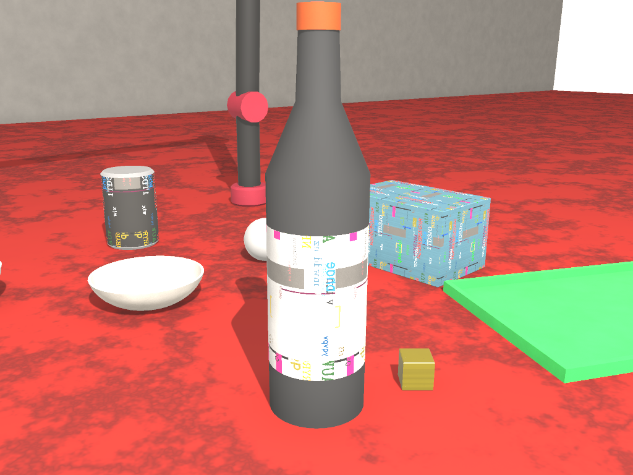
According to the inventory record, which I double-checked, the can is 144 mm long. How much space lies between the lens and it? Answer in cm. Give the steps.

Real size = 14.4 cm (your figure)
Endpoints: (126, 165), (132, 249)
Size in pixels = sqrt((132 - 126)**2 + (249 - 165)**2) = 84 px
Focal length ~ 610 px
Distance = focal length * real size / size in pixels = 610 * 14.4 / 84 = 104.6 cm
